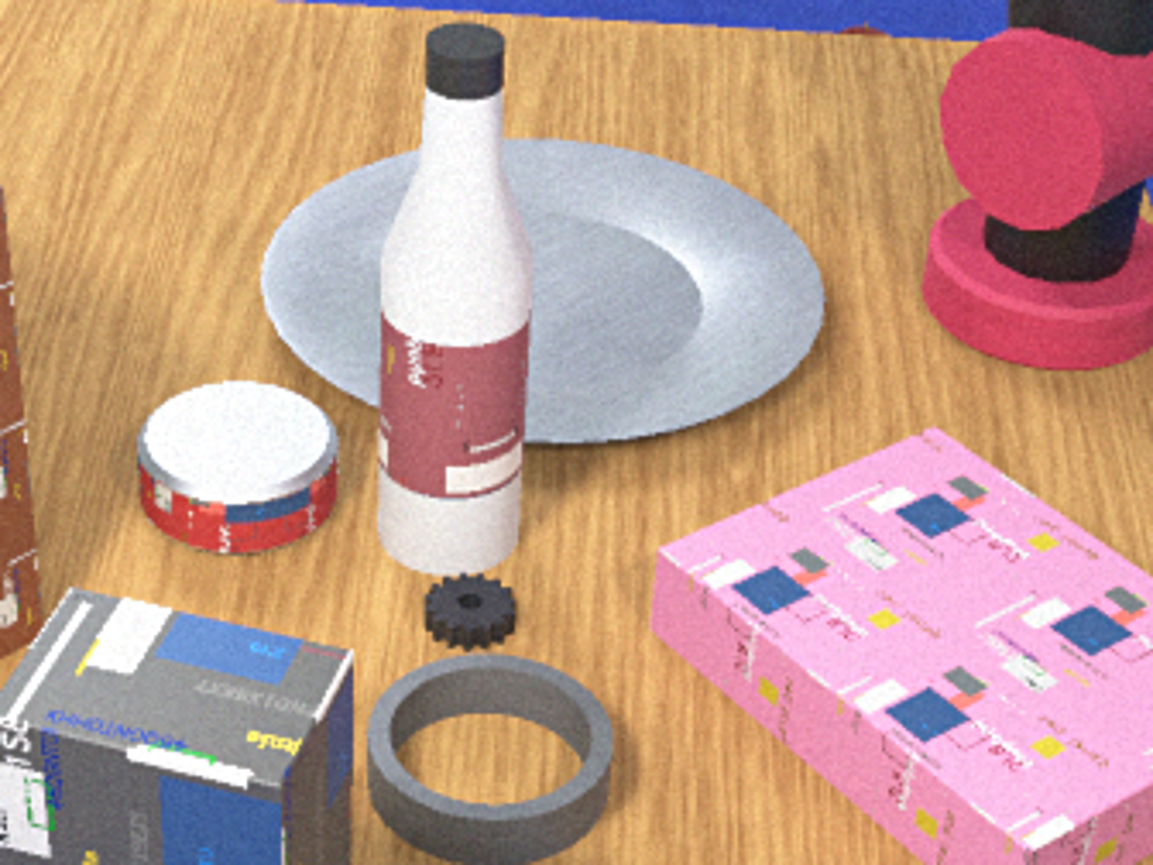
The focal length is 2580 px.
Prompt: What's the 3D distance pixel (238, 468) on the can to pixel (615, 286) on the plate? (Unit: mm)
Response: 261 mm.

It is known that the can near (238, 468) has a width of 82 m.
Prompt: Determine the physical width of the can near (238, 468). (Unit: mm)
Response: About 82 mm, going by the photo. Is 82 m a typo?

